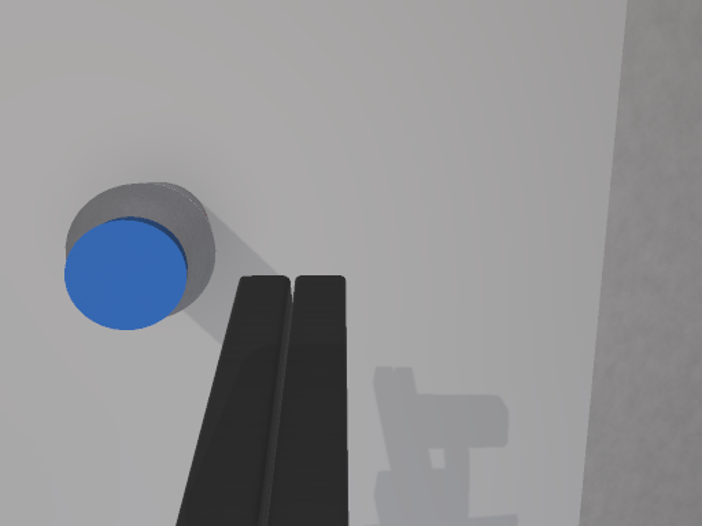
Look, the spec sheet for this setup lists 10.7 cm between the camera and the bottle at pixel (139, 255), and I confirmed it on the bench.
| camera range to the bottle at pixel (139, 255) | 10.7 cm. |
